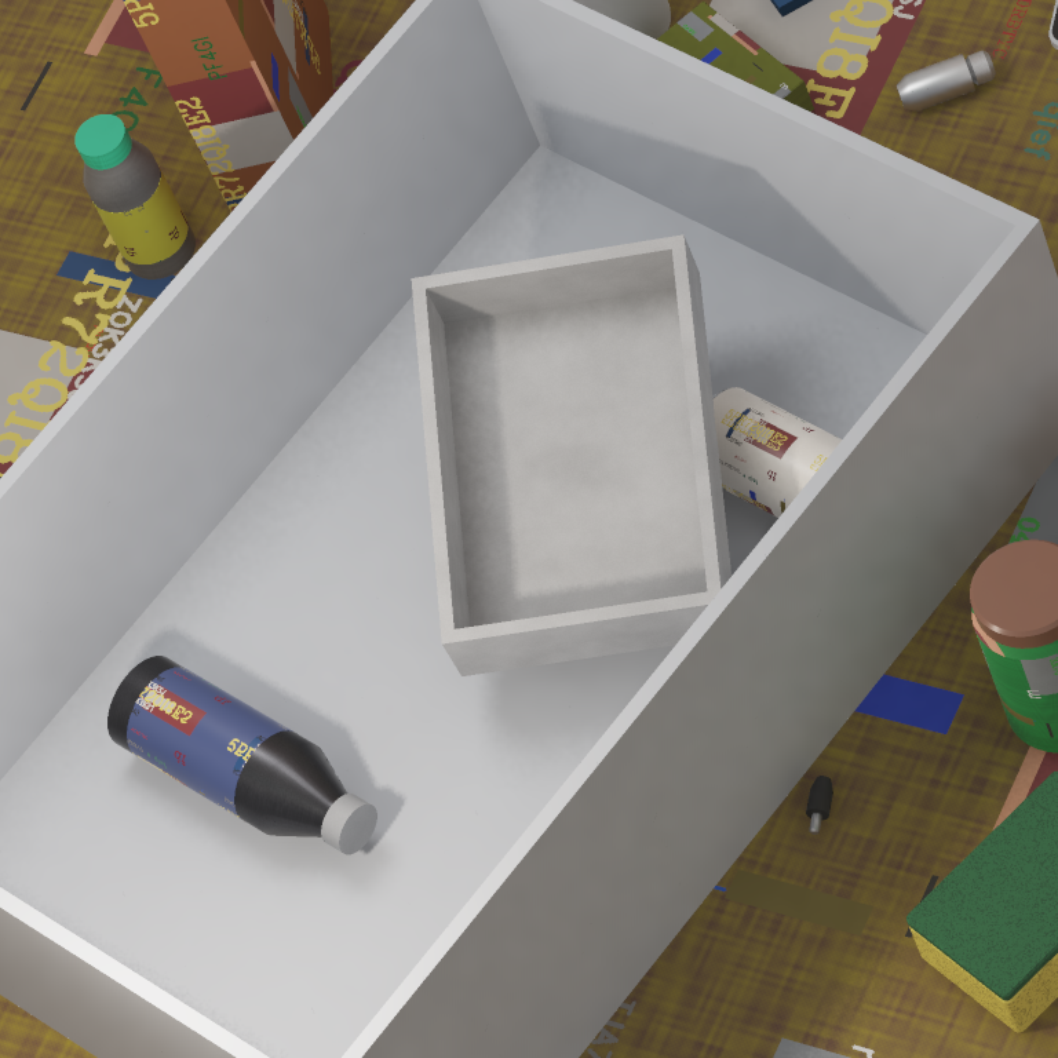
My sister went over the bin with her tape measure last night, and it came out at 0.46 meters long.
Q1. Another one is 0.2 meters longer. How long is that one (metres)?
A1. 0.66 meters

